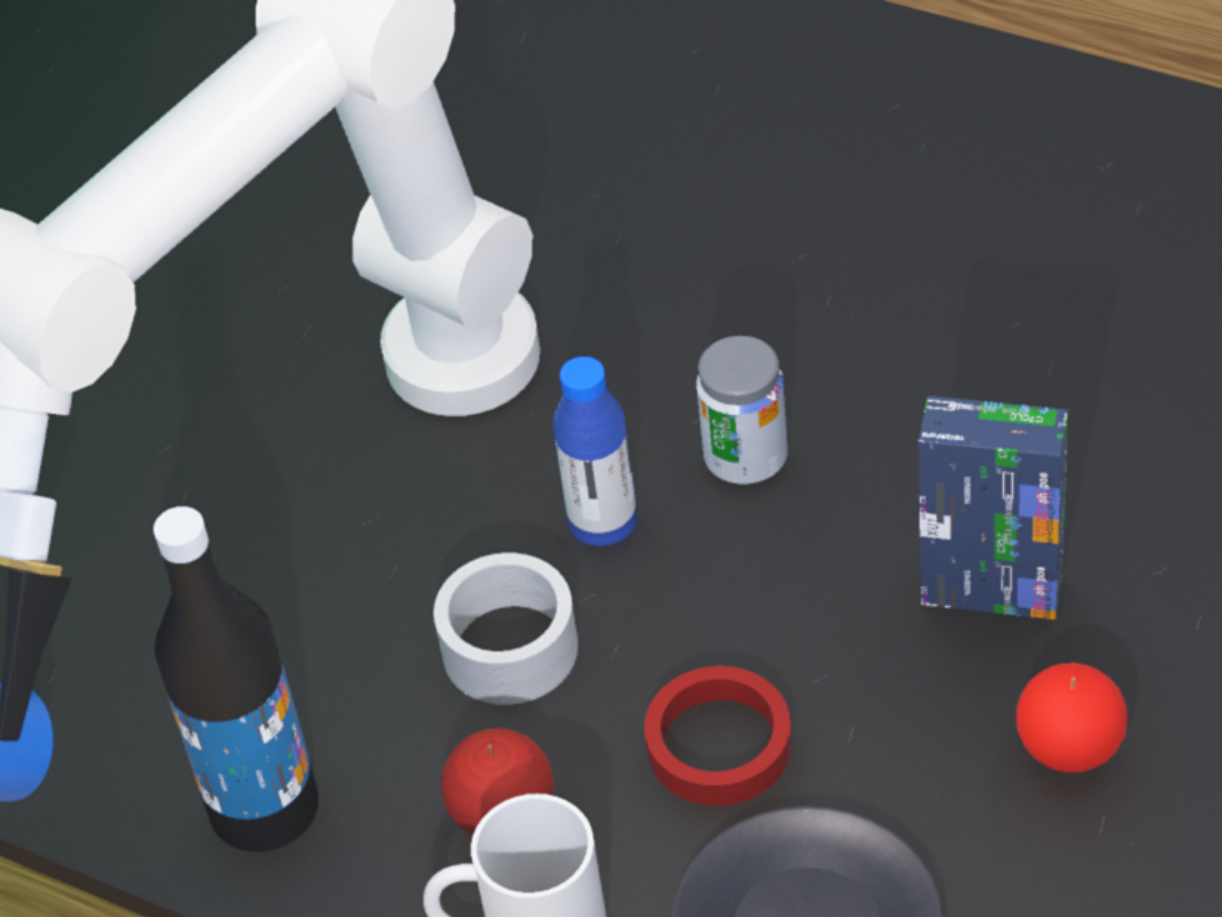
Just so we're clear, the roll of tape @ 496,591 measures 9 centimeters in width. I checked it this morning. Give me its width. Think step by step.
Real size = 9.0 cm (as stated)
So the width is 9.0 cm.
